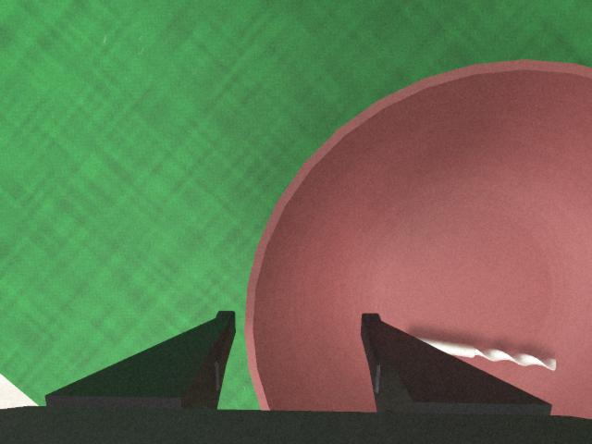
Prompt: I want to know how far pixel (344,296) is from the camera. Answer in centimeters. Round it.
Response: 18 cm

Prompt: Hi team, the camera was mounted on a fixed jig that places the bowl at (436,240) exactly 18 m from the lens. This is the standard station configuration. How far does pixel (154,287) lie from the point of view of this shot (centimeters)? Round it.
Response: 19 cm

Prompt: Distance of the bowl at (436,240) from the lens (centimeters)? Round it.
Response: That 18 m doesn't fit this picture. I'd estimate 18 cm.

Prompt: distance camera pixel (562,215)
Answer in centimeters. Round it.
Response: 17 cm

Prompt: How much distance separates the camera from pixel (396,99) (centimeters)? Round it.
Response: 13 cm

